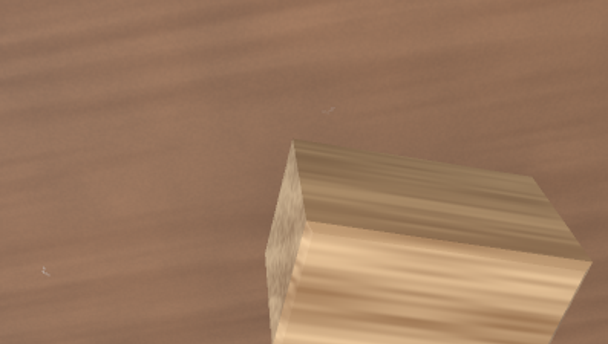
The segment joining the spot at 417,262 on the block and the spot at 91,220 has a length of 8 centimetres.
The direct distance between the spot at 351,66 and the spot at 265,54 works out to 1.9 centimetres.
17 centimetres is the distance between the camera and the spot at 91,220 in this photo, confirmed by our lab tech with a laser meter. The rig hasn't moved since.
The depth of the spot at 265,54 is 15.5 centimetres.
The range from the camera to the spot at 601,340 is 20.2 centimetres.
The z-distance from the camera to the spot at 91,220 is 17 centimetres.
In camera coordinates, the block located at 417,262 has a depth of 13.9 centimetres.
